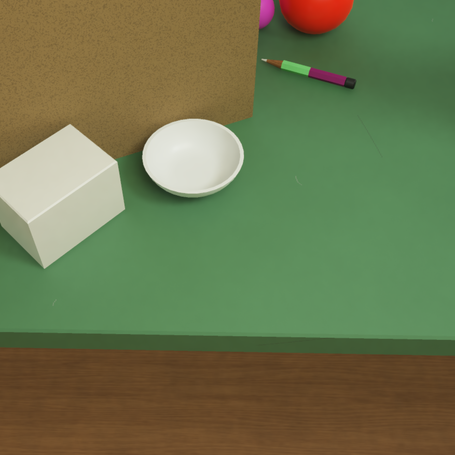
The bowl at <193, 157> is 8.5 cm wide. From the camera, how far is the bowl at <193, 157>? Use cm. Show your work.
Physical size ≈ 8.5 cm (given)
Opposite edges: (142, 158), (243, 158)
Size in the image = 243 - 142 = 101 px
Focal length ≈ 640 px
Distance from the camera = focal length · physical size / size in the image = 640 · 8.5 / 101 = 53.9 cm
